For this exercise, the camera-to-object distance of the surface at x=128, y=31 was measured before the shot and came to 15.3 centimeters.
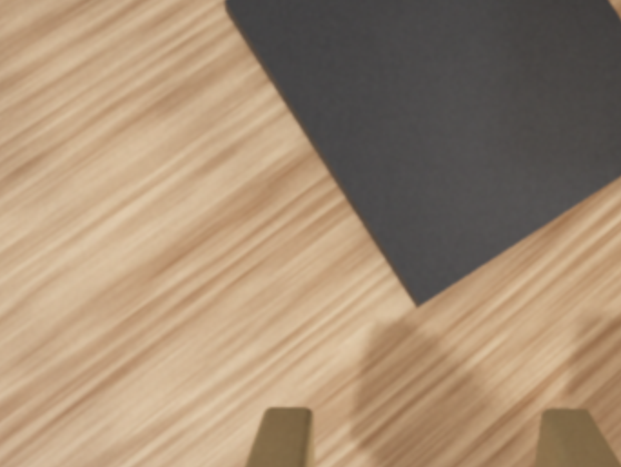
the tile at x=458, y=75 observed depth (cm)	15.1
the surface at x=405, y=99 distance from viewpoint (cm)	14.9
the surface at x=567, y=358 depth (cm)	14.3
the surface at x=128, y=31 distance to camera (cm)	15.3
